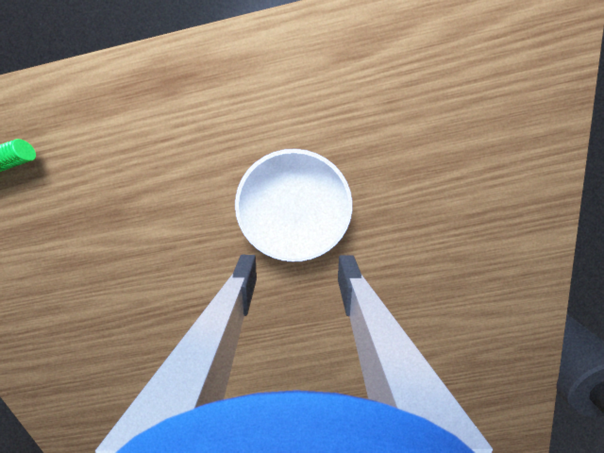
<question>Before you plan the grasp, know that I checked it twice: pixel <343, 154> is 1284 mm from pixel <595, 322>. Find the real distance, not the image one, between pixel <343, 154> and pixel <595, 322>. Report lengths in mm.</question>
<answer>1284 mm</answer>
